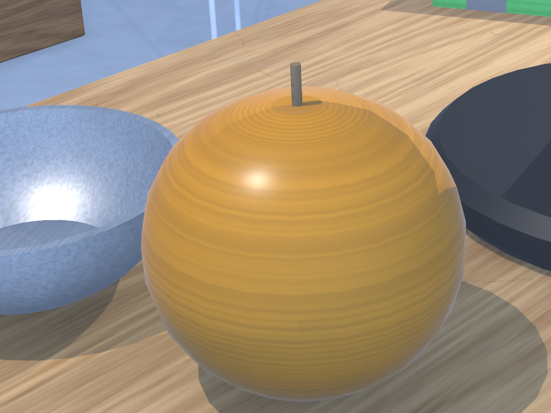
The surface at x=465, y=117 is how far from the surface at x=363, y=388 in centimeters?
15.3
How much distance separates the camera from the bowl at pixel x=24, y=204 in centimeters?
37.5
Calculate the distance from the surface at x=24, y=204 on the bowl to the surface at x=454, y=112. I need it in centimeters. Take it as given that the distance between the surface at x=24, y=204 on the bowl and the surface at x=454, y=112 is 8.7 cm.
8.7
